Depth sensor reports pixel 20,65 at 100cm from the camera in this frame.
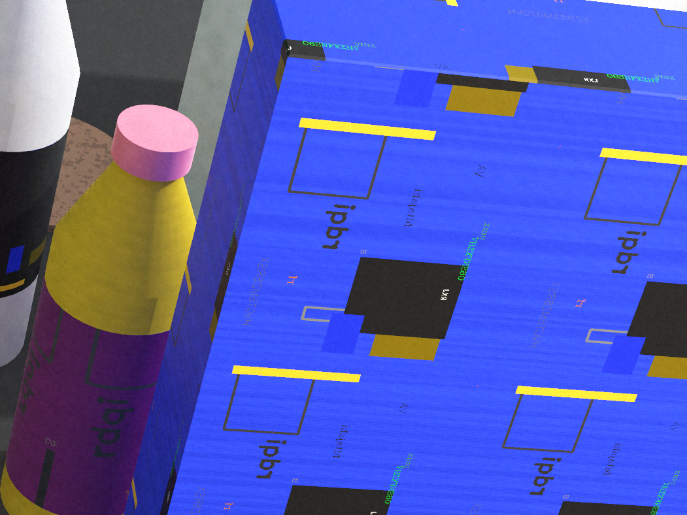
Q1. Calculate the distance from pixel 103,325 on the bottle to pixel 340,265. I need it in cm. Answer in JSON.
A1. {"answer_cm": 14}

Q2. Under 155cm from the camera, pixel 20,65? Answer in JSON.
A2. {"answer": true}

